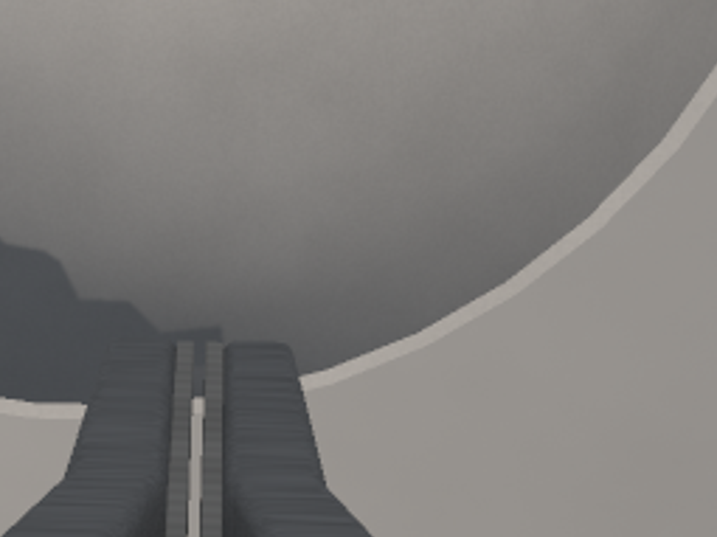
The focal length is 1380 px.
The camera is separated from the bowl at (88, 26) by 0.242m.
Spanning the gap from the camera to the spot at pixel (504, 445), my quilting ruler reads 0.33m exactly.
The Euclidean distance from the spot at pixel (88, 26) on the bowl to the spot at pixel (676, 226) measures 0.134m.
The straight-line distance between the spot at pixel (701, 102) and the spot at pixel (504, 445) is 0.144m.
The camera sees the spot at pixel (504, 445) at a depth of 0.33m.
